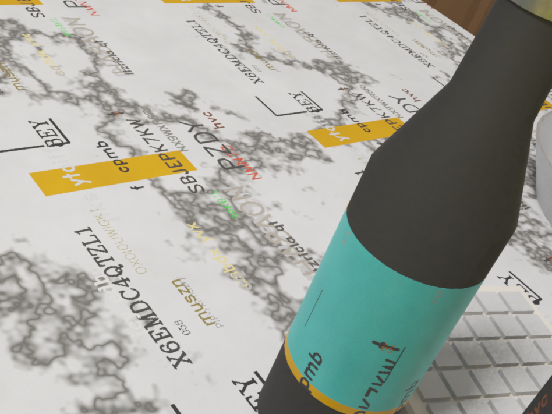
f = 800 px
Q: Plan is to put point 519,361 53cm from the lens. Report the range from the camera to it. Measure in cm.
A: In camera coordinates, point 519,361 has a depth of 44.1 centimeters.
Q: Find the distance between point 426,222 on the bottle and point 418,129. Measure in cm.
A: The Euclidean distance from point 426,222 on the bottle to point 418,129 measures 3.3 centimeters.
